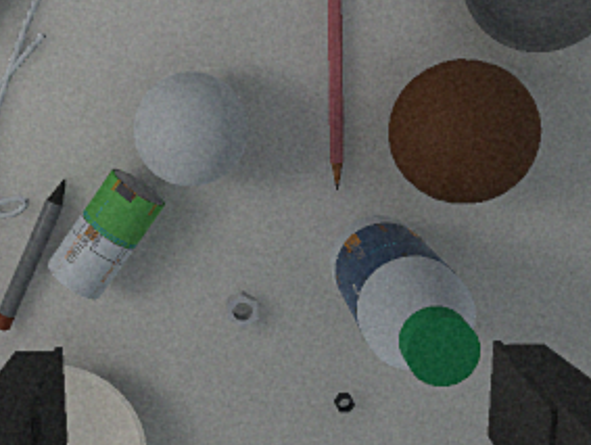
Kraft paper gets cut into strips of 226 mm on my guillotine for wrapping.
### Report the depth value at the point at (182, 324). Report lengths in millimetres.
474

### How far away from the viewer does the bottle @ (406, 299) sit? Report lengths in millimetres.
379

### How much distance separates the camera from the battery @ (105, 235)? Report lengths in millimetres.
421

